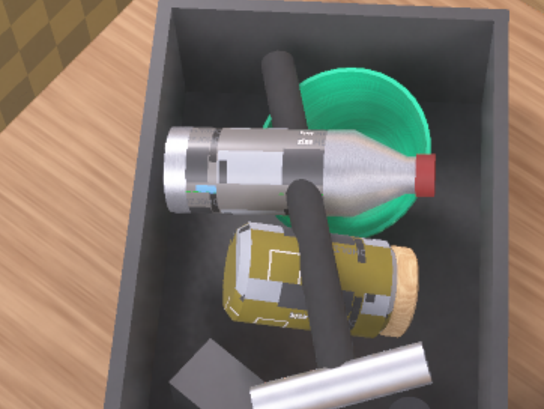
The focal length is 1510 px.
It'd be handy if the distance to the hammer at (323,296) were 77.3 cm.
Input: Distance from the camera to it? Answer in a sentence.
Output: It's roughly 96.7 cm from the lens.
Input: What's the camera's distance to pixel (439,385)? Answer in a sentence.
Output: The camera is 109.7 cm from pixel (439,385).
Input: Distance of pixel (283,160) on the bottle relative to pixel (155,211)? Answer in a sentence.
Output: I'd say 11.2 cm.
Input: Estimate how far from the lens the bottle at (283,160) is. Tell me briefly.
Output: 103.4 cm.
